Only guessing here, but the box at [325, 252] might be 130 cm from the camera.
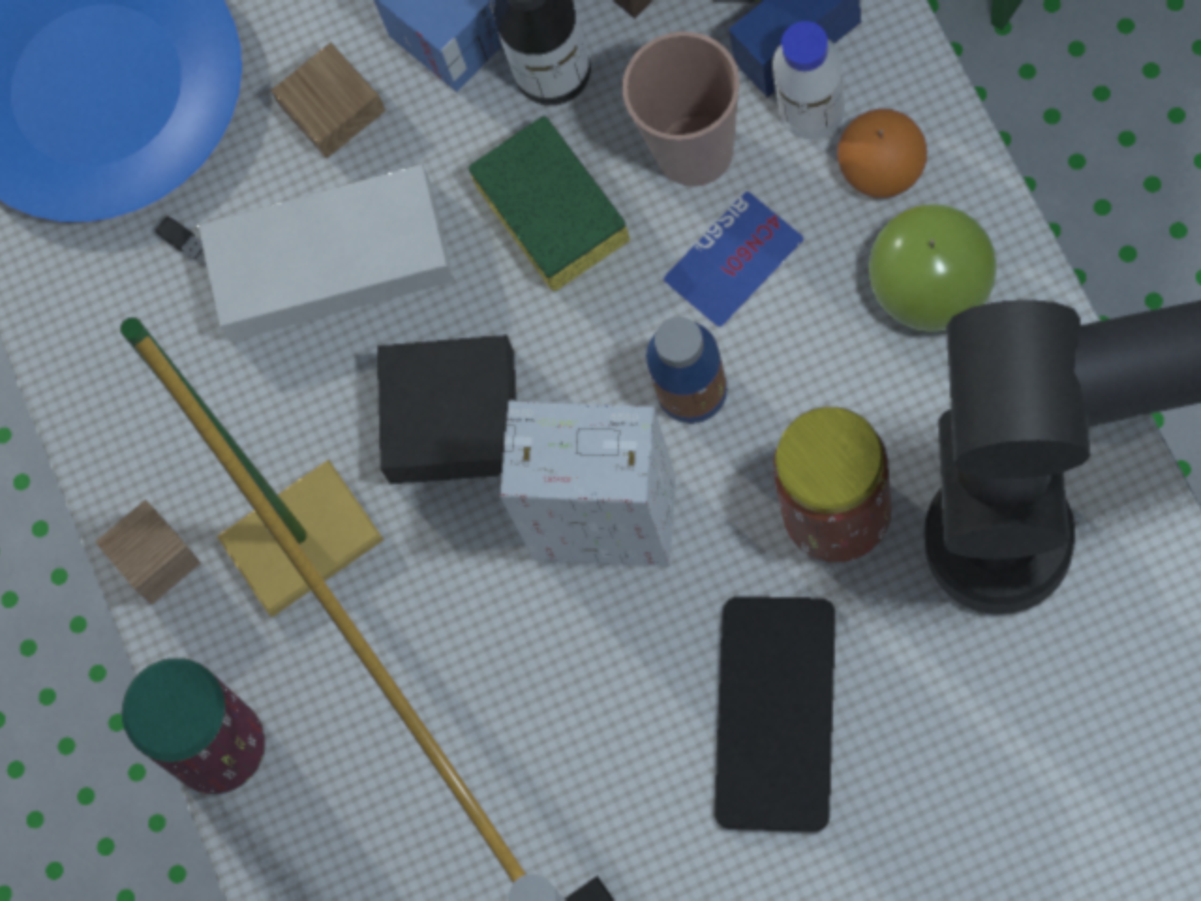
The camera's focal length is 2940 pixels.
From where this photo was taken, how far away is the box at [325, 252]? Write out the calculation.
Real size ≈ 16.3 cm
Edge pixels: (210, 284), (440, 222)
Apparent size = √((440 - 210)² + (284 - 222)²) = 238 px
Depth = focal length · real size / apparent size = 2940 · 16.3 / 238 = 201.4 cm
